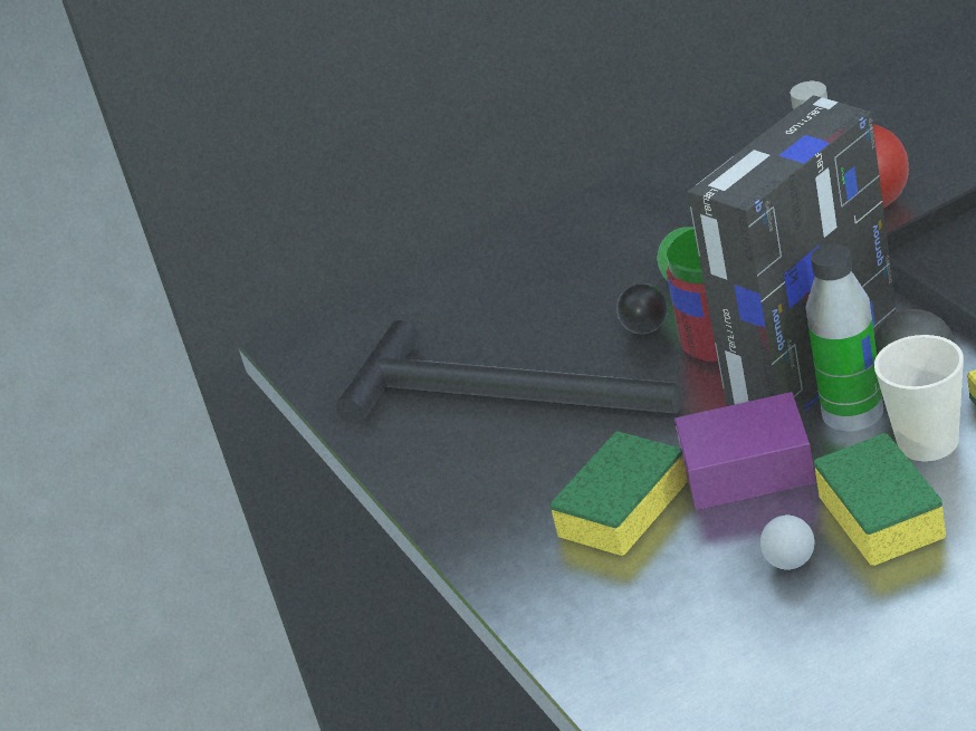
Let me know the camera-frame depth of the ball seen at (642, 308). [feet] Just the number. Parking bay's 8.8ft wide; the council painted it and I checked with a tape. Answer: 6.5
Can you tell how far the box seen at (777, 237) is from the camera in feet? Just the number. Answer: 5.9
